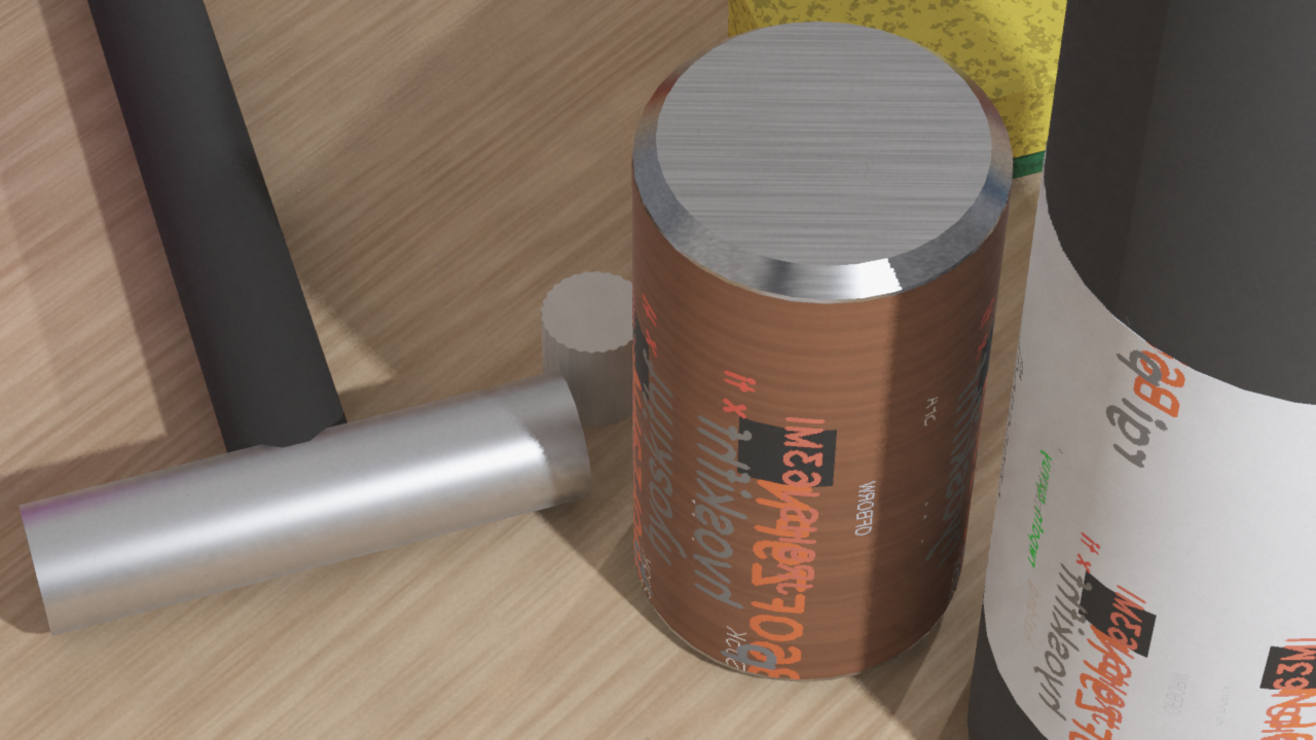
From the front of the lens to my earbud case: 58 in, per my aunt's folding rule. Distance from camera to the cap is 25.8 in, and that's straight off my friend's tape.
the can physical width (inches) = 2.5
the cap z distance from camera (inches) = 25.8
